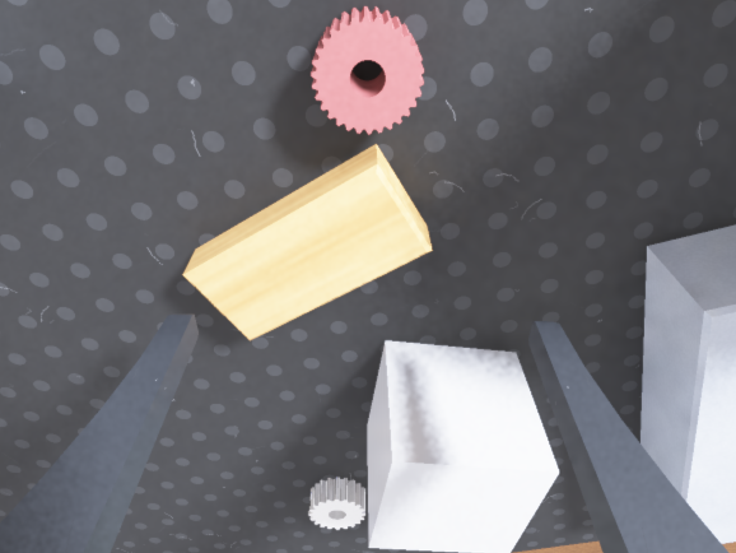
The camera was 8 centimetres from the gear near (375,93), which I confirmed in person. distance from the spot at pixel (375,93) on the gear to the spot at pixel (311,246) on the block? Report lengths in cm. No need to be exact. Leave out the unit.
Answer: 3
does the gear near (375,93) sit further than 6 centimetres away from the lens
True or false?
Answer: true
